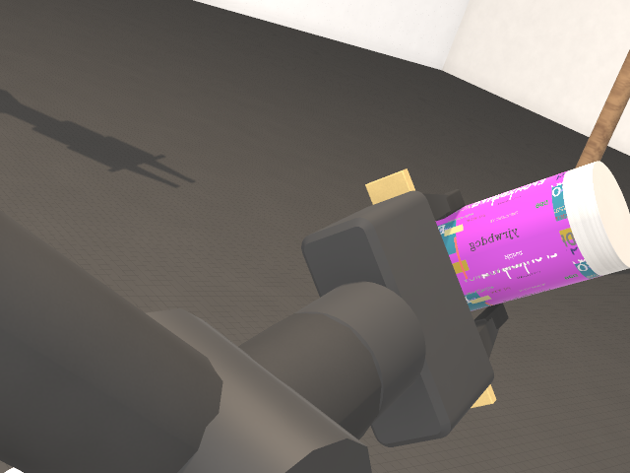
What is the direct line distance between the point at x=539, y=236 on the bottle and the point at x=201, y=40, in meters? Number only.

2.081

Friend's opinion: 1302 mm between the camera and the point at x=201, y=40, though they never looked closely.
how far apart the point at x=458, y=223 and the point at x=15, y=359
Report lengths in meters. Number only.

0.299

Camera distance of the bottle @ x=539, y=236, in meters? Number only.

0.431

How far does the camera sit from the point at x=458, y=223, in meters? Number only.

0.462

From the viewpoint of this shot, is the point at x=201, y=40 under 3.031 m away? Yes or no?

Yes

